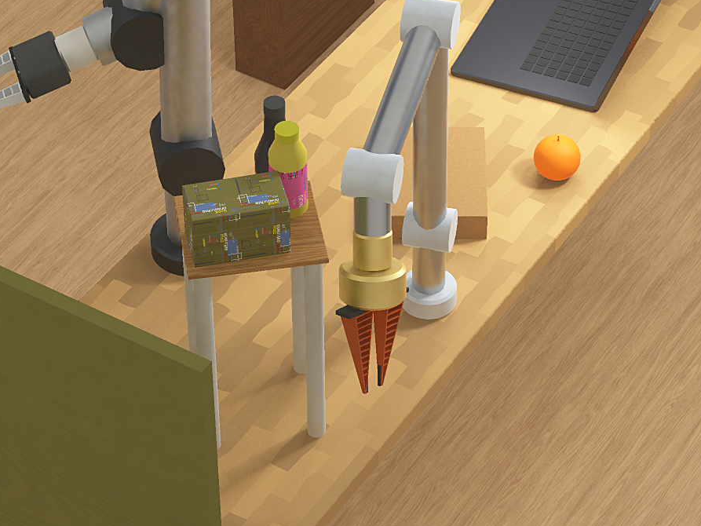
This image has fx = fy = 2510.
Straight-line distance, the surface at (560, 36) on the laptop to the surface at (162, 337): 0.87 metres.
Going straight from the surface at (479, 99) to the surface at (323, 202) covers 0.33 metres.
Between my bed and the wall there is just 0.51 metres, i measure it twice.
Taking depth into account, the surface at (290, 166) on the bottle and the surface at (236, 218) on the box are 0.1 metres apart.
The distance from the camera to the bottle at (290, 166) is 3.06 metres.
